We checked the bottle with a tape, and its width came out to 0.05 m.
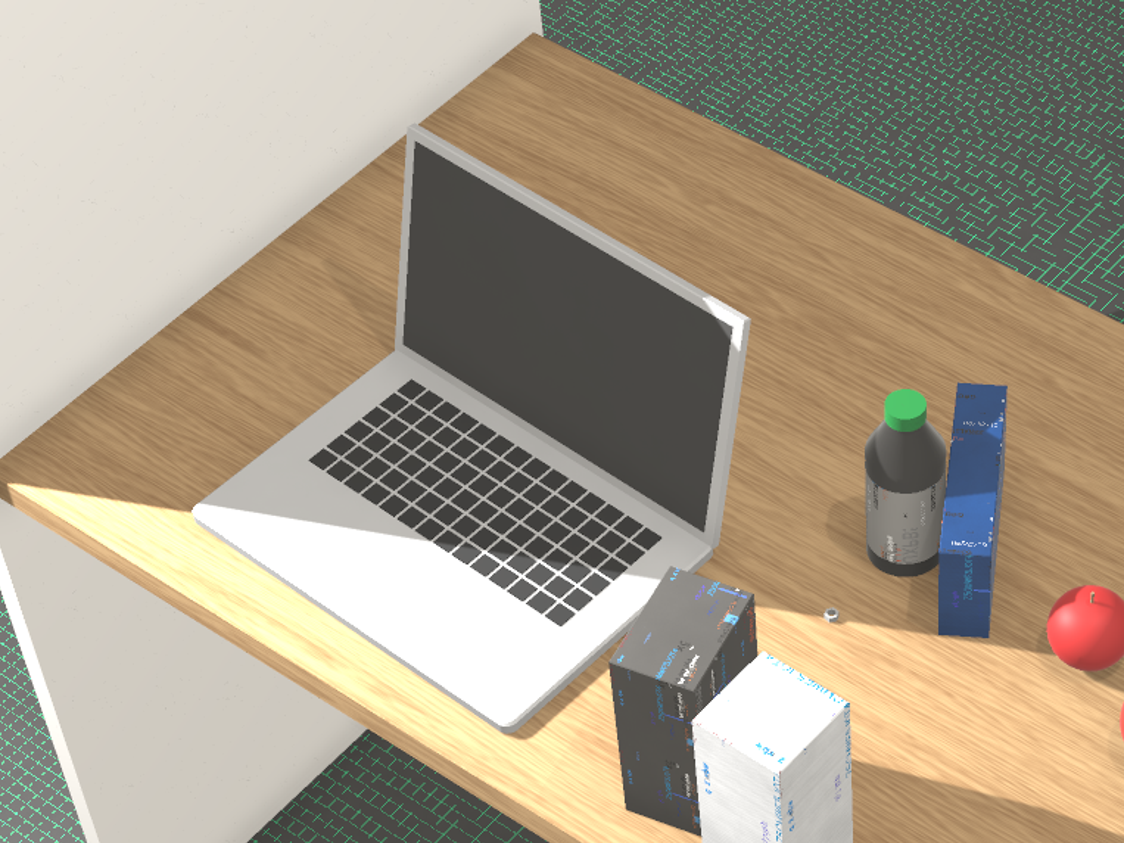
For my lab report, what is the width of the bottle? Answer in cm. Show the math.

Physical size ≈ 5.0 cm (your figure)
So the width is 5.0 cm.
